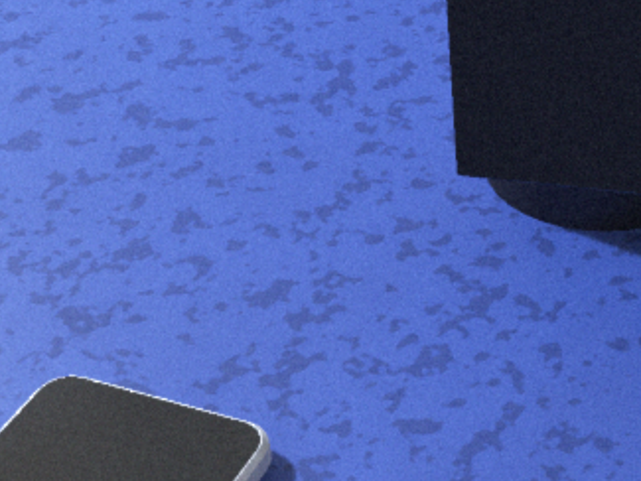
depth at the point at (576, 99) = 12.2 inches.
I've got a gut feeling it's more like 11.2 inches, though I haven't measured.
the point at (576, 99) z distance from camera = 12.2 inches.
